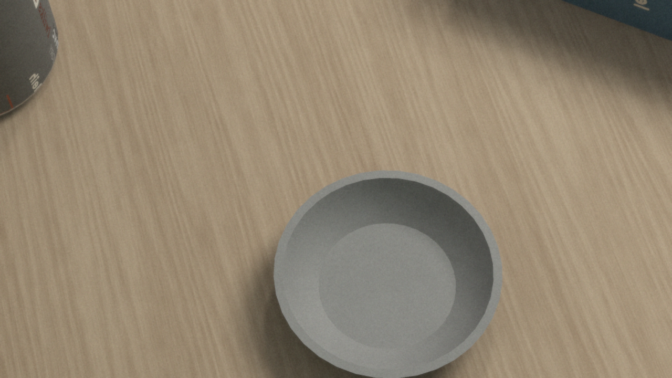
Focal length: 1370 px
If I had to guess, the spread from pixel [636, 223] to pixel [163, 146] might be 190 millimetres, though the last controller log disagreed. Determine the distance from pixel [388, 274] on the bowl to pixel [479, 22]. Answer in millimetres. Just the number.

114

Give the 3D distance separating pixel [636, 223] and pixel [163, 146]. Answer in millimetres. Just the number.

172

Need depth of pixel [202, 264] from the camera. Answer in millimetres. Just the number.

479

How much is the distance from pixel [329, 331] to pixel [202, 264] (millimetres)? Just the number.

53

